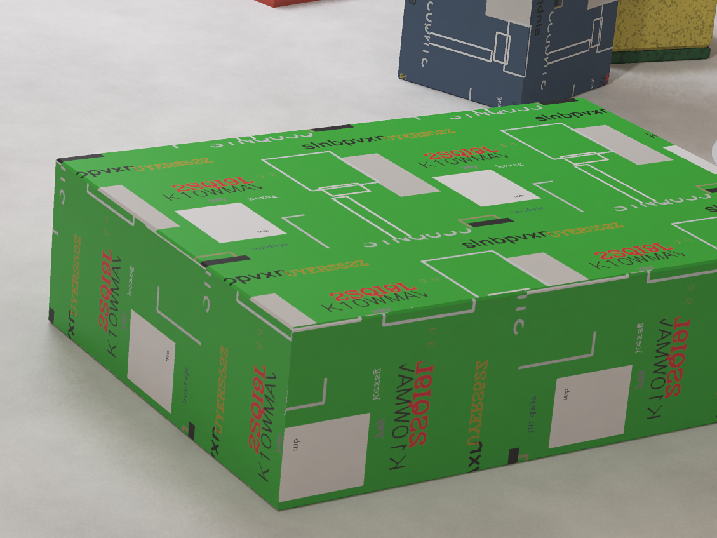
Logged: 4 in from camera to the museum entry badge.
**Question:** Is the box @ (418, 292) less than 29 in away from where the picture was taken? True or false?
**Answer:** False.

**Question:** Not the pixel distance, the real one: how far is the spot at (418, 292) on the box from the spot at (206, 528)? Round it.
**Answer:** About 4 in.

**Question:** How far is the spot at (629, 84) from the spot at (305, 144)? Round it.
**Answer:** About 14 in.

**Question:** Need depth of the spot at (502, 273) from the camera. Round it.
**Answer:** About 35 in.

